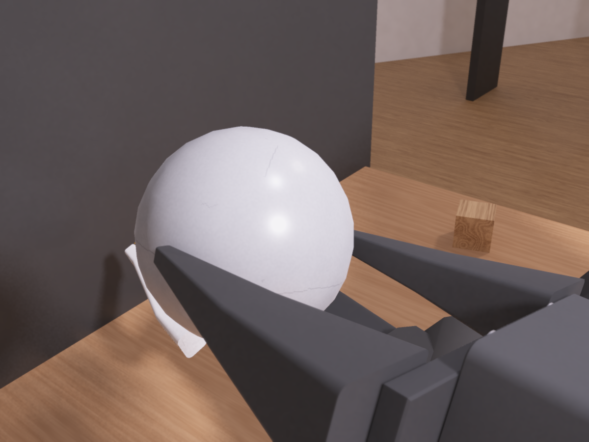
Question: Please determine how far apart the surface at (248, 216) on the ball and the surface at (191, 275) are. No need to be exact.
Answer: The surface at (248, 216) on the ball and the surface at (191, 275) are 1 inch apart.

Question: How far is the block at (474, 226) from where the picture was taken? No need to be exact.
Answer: The camera depth at the block at (474, 226) is 26 inches.

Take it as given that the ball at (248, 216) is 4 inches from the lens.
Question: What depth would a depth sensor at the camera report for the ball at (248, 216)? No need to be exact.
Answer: Along the camera's viewing axis, the ball at (248, 216) is 4 inches out.

